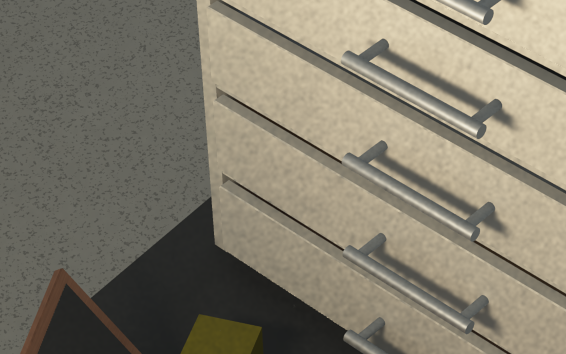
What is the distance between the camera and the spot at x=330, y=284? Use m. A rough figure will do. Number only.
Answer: 1.5
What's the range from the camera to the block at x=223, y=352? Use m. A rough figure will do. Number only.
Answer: 1.4
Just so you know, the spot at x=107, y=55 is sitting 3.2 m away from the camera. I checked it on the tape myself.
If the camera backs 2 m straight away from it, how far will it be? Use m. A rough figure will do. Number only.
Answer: 5.2
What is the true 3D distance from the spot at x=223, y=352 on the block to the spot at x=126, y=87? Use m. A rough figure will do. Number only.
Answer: 1.8
